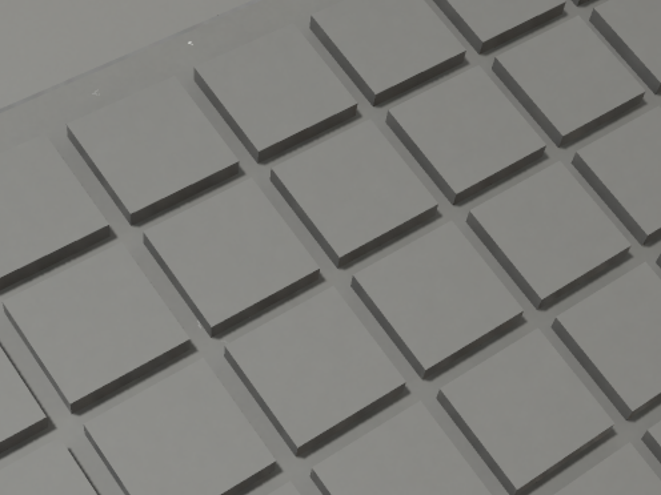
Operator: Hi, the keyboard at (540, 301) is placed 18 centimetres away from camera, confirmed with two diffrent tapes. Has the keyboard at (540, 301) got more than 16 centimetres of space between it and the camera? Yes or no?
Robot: Yes.
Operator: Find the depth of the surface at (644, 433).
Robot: Approx. 17 centimetres.
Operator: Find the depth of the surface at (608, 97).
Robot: Approx. 20 centimetres.
